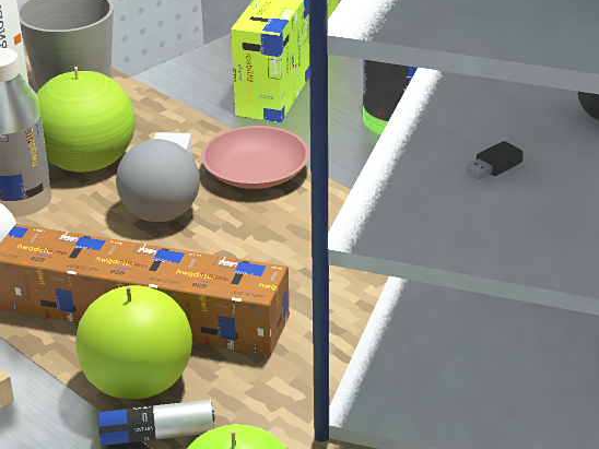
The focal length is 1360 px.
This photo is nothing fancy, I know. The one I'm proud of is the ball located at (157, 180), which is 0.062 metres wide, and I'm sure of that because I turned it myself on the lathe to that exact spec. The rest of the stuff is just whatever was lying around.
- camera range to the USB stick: 0.832 metres
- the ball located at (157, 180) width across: 0.062 metres
